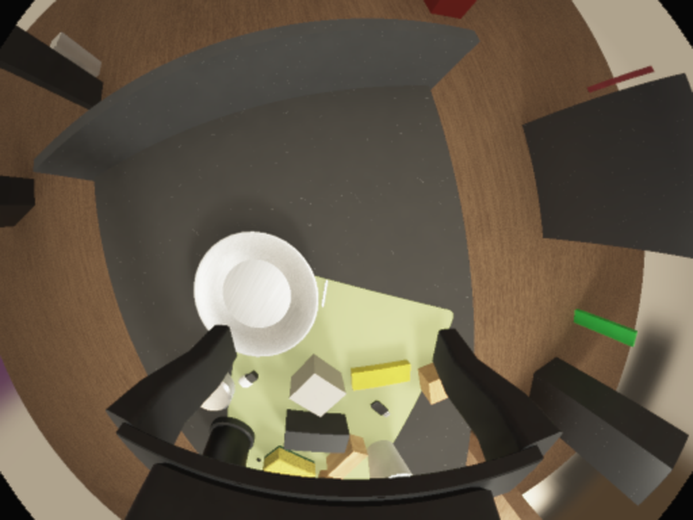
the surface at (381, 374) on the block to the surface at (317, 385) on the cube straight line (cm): 11.2
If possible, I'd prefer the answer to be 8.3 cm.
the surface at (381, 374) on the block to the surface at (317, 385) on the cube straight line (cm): 11.2
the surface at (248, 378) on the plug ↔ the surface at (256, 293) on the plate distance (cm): 14.2
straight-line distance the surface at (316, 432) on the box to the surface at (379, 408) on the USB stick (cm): 12.6
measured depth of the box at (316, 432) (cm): 33.6
